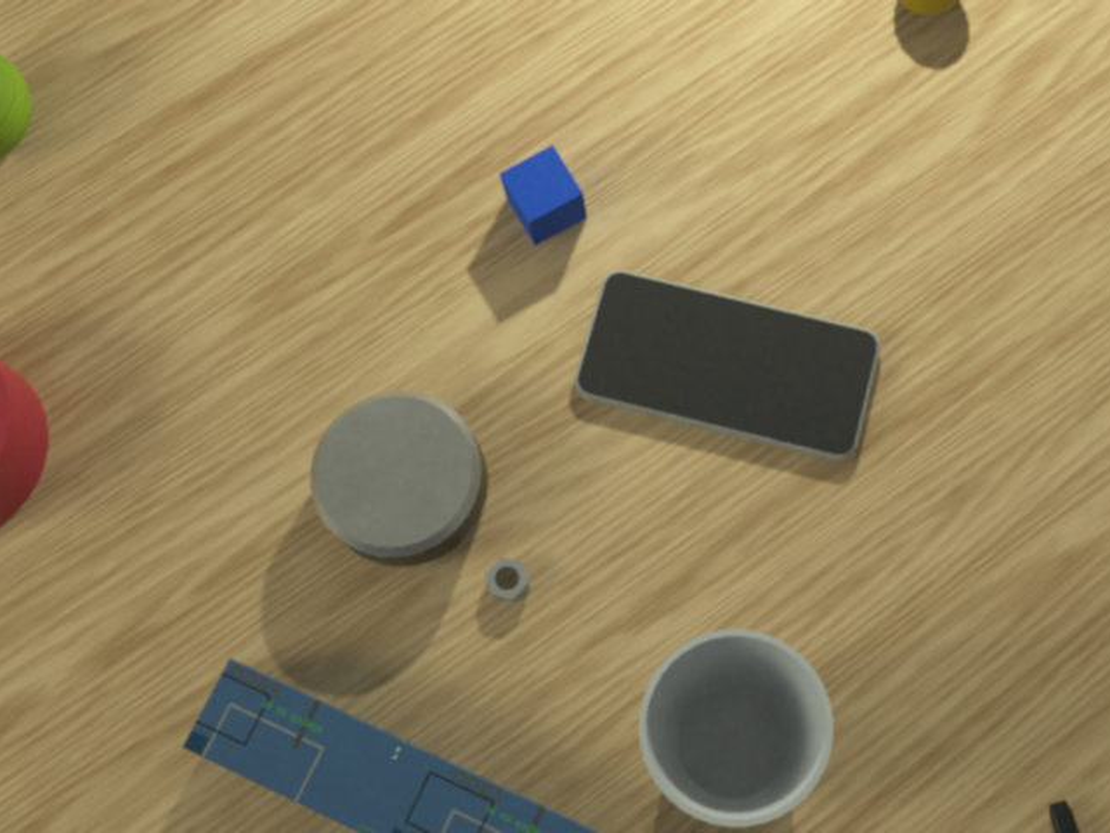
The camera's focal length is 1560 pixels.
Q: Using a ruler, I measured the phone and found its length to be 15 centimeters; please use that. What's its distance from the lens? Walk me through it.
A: Actual span = 15.0 cm (from the question)
Endpoints: (589, 332), (868, 399)
Span in the image = √((868 − 589)² + (399 − 332)²) = 287 px
Depth = focal length × actual span / span in the image = 1560 × 15.0 / 287 = 81.5 cm
